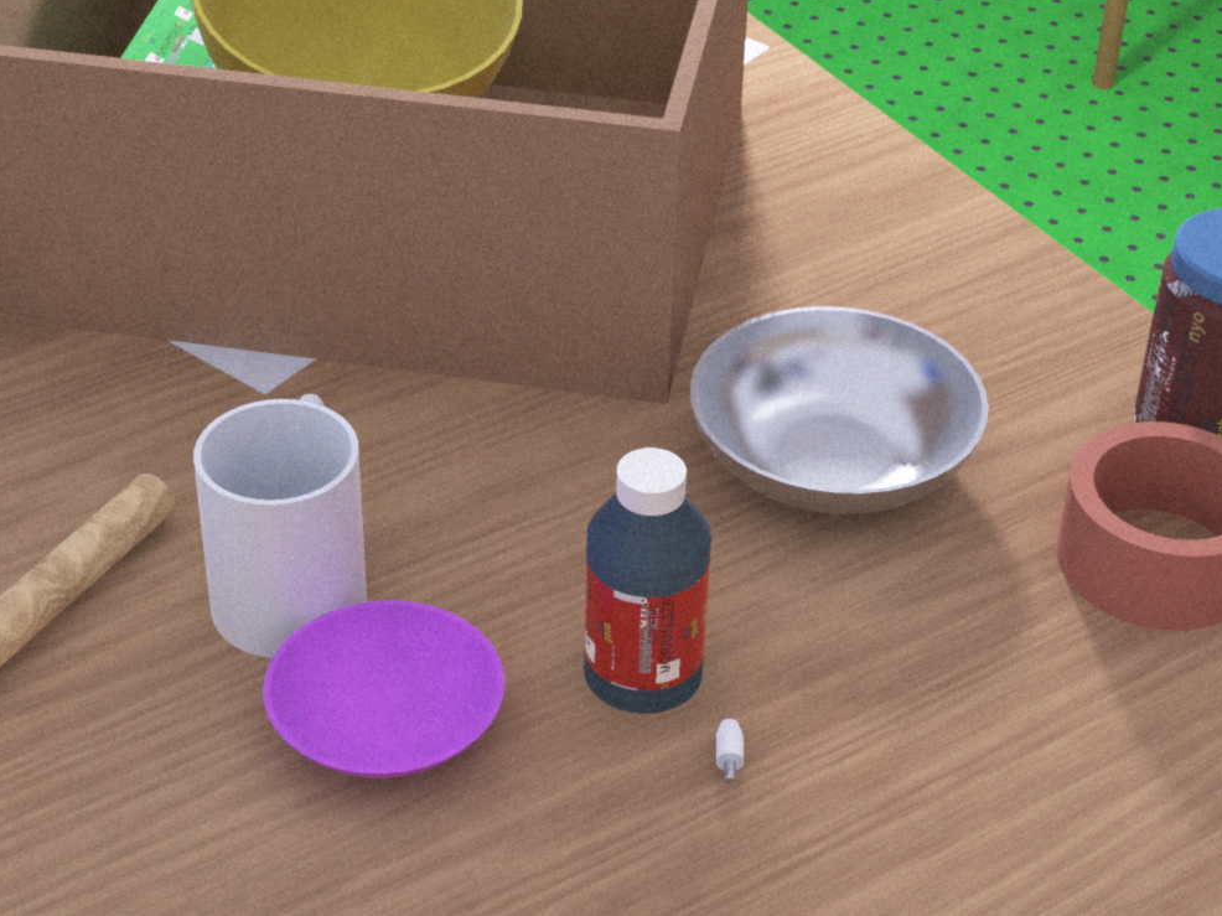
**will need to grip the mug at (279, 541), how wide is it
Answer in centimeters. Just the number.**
7.2

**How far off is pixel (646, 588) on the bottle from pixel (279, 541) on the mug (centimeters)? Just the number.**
16.7

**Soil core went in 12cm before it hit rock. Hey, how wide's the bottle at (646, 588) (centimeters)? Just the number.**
5.4

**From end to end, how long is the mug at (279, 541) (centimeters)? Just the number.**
10.7

